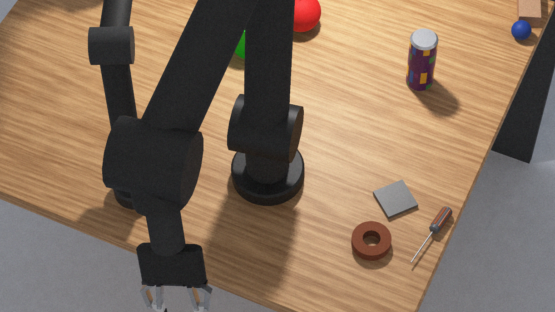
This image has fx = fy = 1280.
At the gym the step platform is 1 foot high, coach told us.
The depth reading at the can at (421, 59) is 7.9 feet.
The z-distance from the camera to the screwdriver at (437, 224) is 7.5 feet.
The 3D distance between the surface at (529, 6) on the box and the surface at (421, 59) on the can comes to 1 foot.
